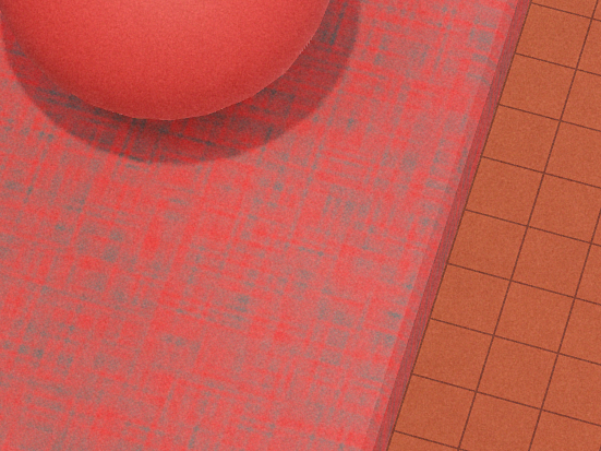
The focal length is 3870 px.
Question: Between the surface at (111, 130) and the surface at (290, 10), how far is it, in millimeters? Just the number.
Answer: 55

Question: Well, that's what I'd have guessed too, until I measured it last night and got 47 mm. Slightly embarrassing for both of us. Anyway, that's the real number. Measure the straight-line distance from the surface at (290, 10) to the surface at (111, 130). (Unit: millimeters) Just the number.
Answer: 47

